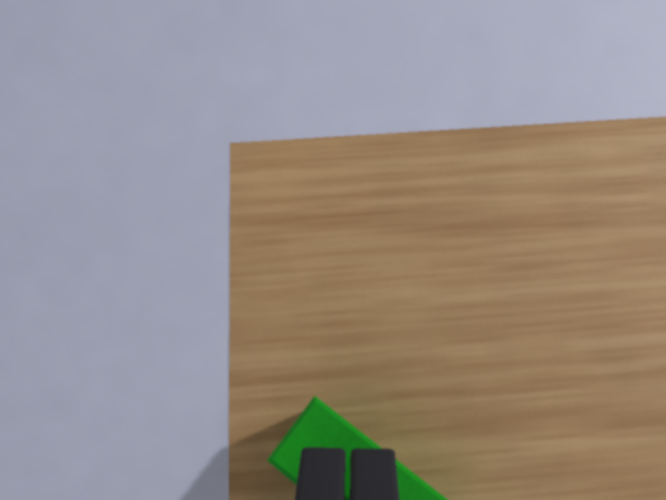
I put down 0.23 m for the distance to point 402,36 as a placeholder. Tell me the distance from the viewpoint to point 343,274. roughly 0.163 m
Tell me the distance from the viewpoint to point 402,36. roughly 0.195 m
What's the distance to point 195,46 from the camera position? roughly 0.194 m
